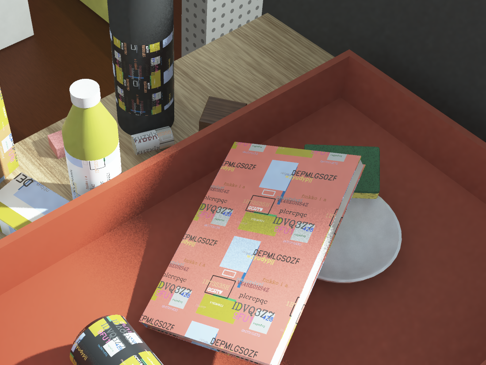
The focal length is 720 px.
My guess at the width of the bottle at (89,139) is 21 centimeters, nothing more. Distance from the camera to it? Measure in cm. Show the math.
Actual span ~ 5.7 cm
Endpoints: (63, 141), (117, 132)
Span in the image = sqrt((117 - 63)**2 + (141 - 132)**2) = 55 px
Distance = focal length * actual span / span in the image = 720 * 5.7 / 55 = 74.6 cm
